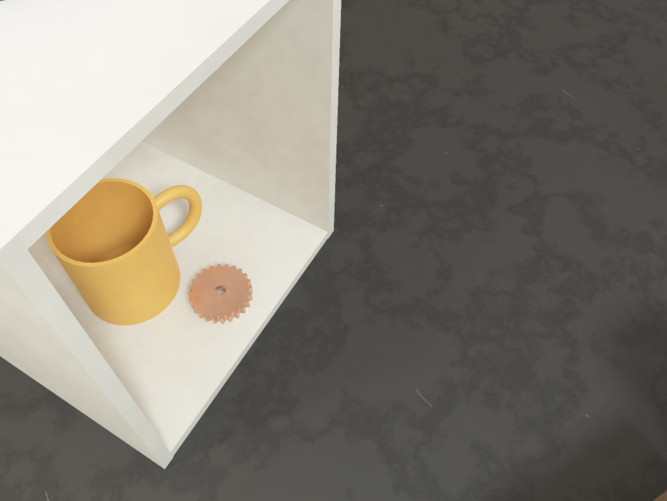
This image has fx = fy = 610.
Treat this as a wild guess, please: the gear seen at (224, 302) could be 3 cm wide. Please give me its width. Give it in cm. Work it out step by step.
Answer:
Distance from the camera: about 47.3 cm
Opposite edges: (189, 300), (252, 286)
Apparent size = sqrt((252 - 189)^2 + (300 - 286)^2) = 65 px
Actual size = distance from the camera * apparent size / focal length = 47.3 * 65 / 610 = 5.0 cm
